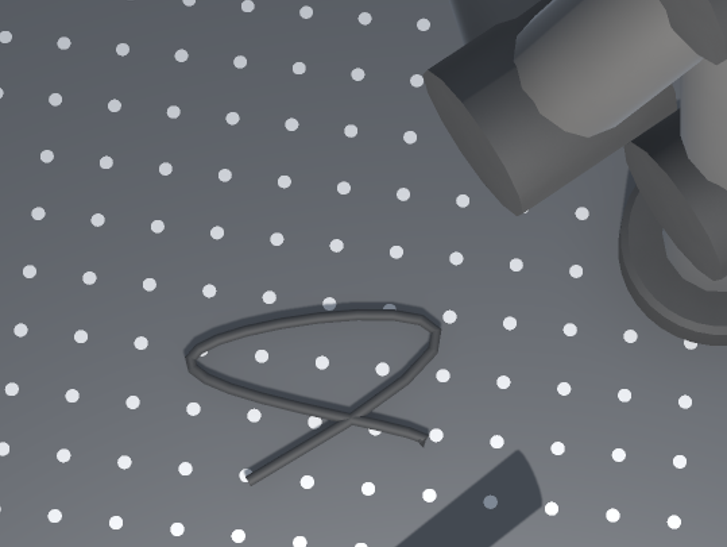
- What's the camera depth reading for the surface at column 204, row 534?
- Roughly 1.7m.
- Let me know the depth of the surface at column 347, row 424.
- Roughly 1.71m.
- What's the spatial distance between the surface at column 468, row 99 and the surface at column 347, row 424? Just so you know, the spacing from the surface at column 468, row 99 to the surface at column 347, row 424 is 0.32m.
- 0.32m.
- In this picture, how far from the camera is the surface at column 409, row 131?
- Roughly 1.78m.
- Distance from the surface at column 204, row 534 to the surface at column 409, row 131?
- Roughly 0.27m.
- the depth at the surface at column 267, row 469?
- Roughly 1.73m.
